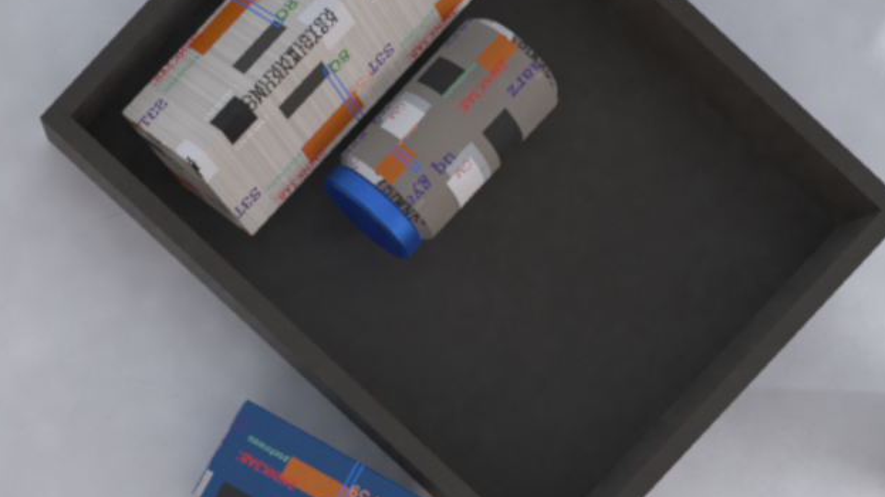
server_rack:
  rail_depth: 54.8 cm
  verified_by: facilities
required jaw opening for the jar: 7 cm
